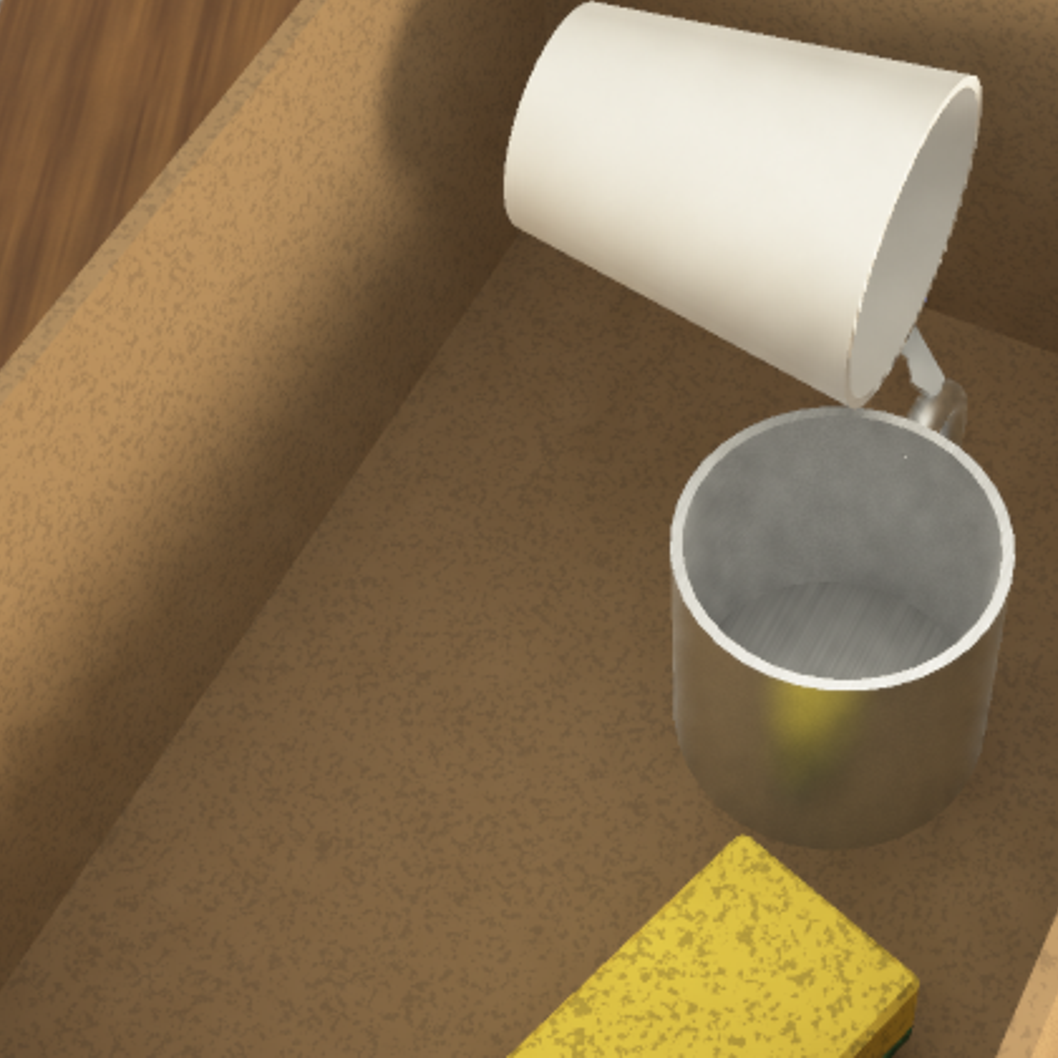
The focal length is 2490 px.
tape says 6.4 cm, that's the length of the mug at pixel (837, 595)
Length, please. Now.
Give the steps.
True span = 6.4 cm (as stated)
No estimate is needed, so the answer is 6.4 cm.
